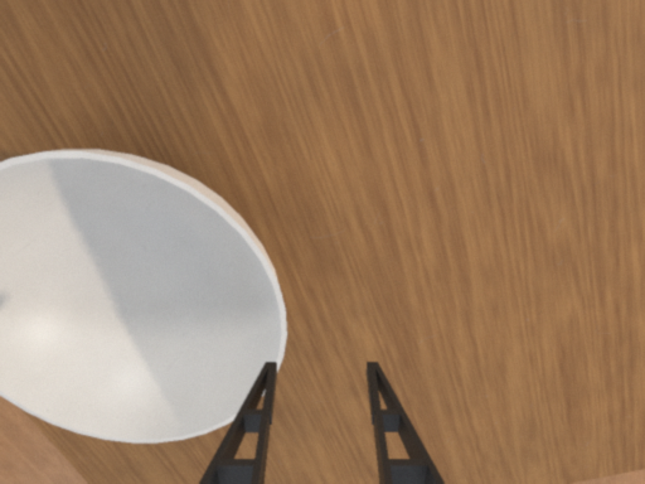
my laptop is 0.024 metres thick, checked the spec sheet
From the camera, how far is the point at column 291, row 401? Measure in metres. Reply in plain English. 0.377 metres from the camera.
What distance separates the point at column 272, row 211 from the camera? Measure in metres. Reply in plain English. Roughly 0.298 metres from the viewpoint.
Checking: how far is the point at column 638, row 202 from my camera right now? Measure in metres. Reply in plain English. I'd estimate 0.292 metres.
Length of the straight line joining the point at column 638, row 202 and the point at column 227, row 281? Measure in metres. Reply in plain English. roughly 0.267 metres
